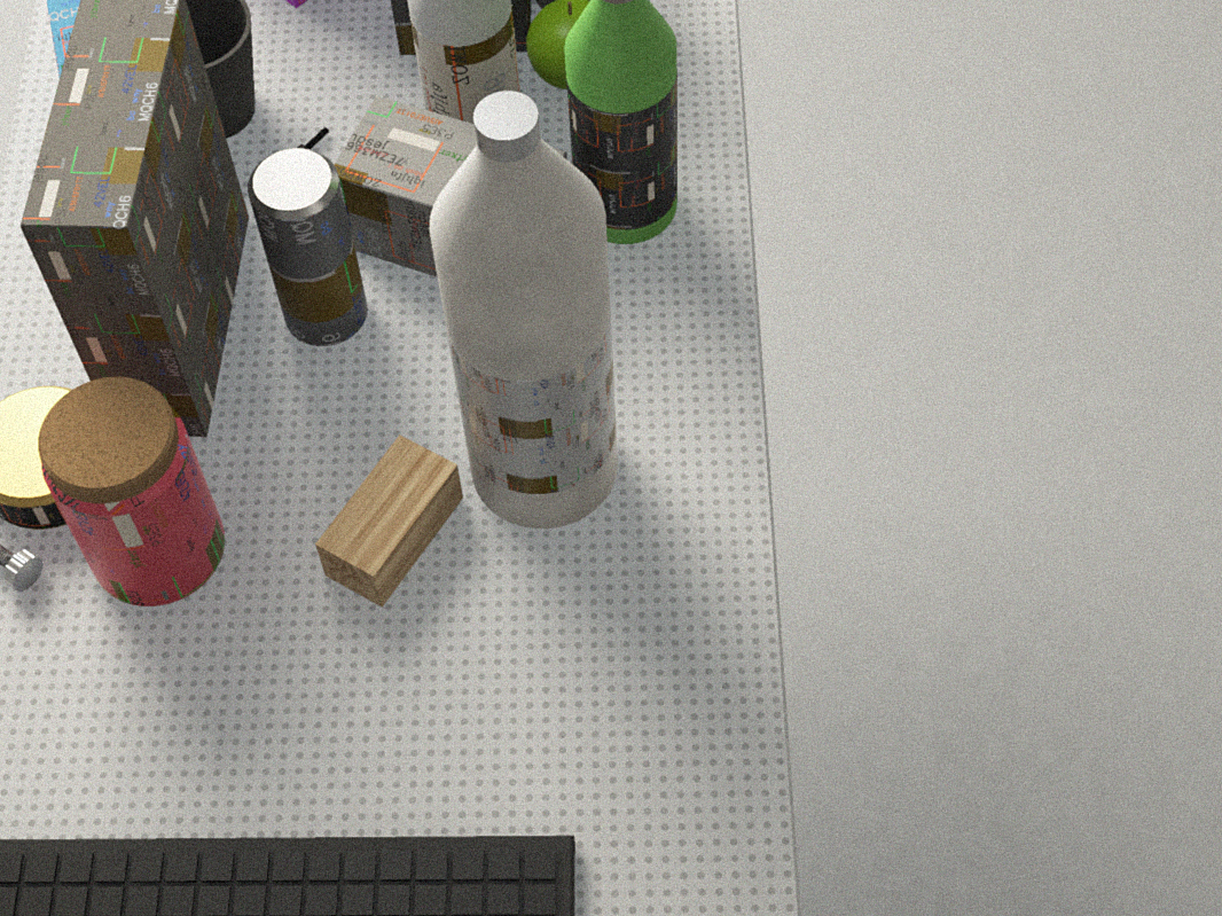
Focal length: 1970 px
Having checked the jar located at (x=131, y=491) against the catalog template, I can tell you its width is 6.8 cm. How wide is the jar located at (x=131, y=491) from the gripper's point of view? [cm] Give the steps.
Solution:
Real span ≈ 6.8 cm (as stated)
No estimate is needed, so the answer is 6.8 cm.
